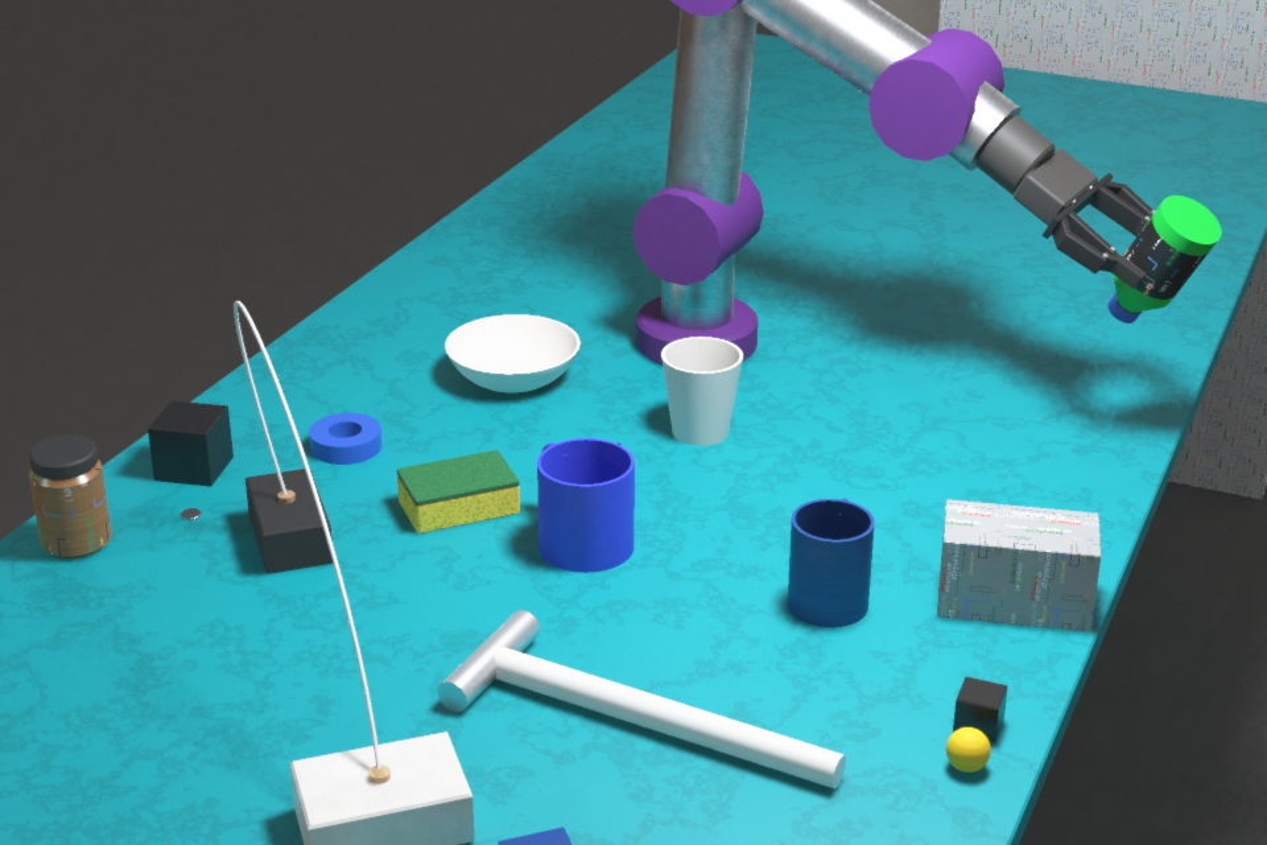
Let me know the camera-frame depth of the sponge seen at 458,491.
1.74 metres.
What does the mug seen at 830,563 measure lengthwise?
0.11 metres.
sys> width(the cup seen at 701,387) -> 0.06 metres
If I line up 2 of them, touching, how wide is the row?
0.12 metres.
